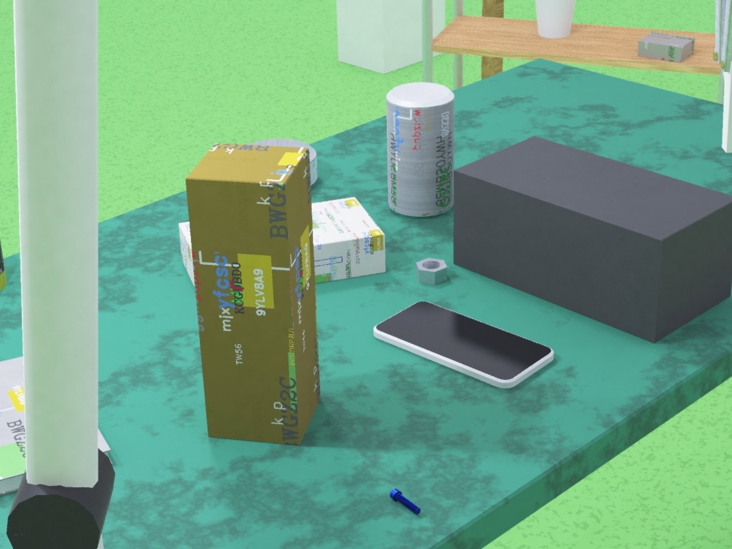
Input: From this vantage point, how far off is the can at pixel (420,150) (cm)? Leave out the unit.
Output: 135.9
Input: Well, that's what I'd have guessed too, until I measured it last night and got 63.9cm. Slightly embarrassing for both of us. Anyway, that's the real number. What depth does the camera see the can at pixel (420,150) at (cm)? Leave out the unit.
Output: 63.9
